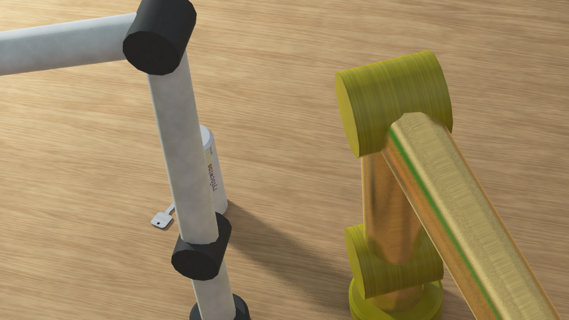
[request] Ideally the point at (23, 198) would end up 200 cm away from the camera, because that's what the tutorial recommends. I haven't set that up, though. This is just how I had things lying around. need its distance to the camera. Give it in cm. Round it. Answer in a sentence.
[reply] That's 165 cm.
